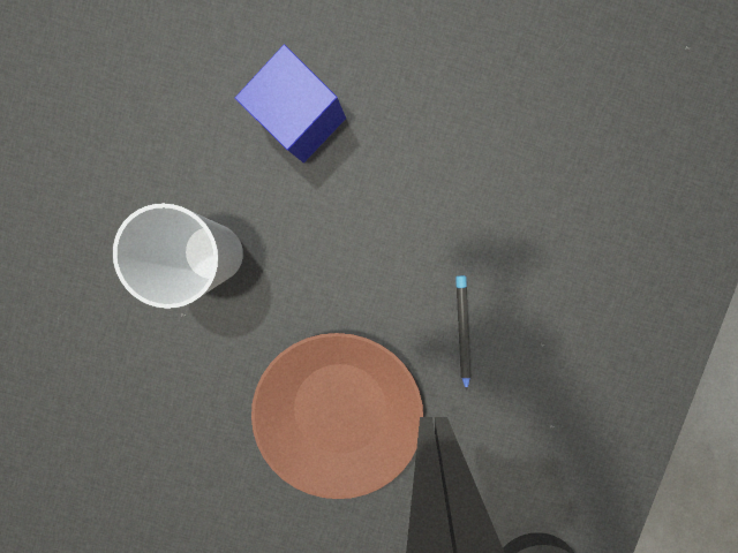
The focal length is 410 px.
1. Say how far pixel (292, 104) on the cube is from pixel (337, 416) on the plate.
The distance is about 28.4cm.
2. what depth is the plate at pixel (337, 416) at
I'd say 40.6cm.
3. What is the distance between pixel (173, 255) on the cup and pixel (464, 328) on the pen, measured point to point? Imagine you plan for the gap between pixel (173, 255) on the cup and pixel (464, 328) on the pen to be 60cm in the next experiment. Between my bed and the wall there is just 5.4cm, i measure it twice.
Around 27.4cm.
